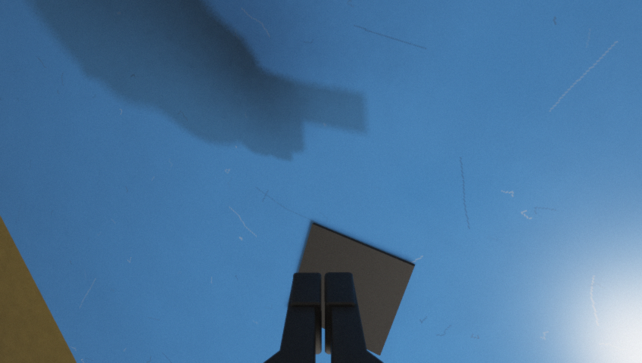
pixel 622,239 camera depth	7 inches
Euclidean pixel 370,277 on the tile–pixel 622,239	5 inches
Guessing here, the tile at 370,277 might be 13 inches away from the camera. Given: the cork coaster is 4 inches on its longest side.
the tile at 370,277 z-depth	9 inches
